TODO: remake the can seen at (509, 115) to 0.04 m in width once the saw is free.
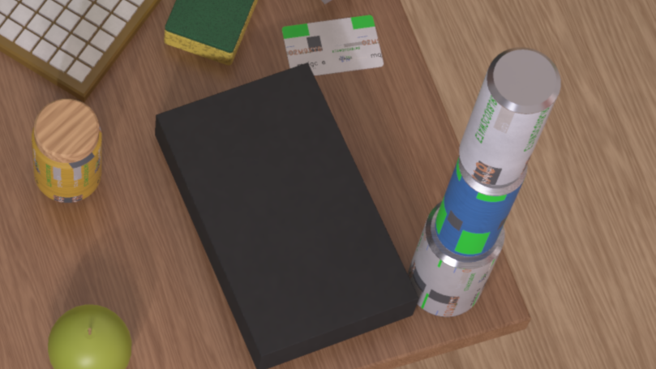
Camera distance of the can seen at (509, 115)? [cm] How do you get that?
Actual span ≈ 5.1 cm
Edges: (475, 103), (542, 129)
Span in pixels = sqrt((542 - 475)^2 + (129 - 103)^2) = 72 px
Focal length ≈ 2130 px
Depth = focal length * actual span / span in pixels = 2130 * 5.1 / 72 = 150.9 cm
